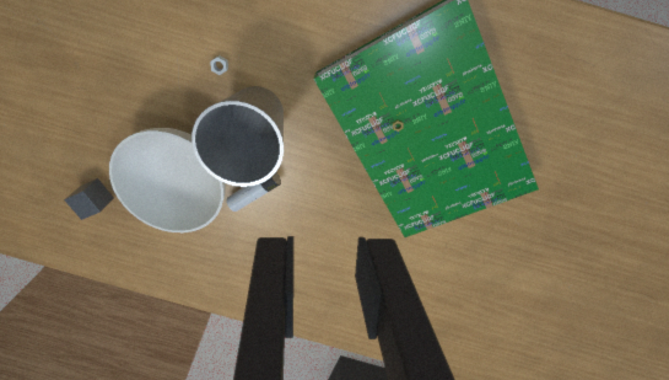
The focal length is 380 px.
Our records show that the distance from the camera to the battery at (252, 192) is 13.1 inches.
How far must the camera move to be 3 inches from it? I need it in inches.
10.1 inches
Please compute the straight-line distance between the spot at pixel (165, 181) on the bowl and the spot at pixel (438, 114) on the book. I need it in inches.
9.7 inches
